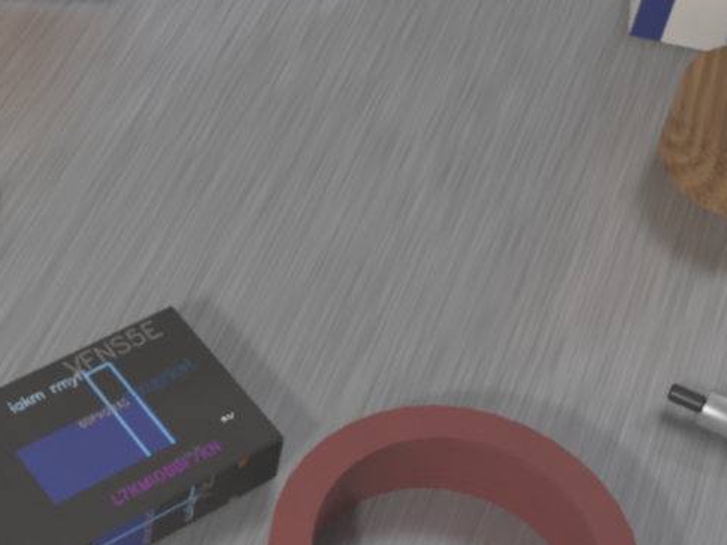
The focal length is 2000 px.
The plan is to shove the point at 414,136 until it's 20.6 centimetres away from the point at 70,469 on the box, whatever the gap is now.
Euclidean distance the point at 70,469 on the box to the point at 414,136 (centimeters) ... 18.4
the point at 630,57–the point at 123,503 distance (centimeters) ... 26.7
